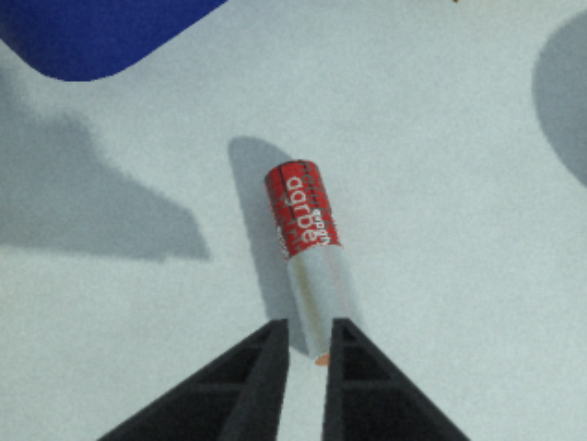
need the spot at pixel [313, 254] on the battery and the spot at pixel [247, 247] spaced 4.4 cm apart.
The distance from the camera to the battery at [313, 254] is 18.6 cm.
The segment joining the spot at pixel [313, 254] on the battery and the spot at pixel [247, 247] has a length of 3.5 cm.
